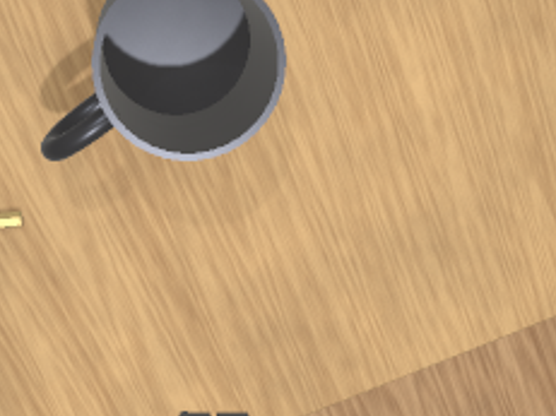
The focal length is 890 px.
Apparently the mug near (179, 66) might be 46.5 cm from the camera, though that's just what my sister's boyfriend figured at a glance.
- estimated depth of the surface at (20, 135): 41.9 cm
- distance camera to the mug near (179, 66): 41.9 cm
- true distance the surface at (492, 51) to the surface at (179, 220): 17.4 cm
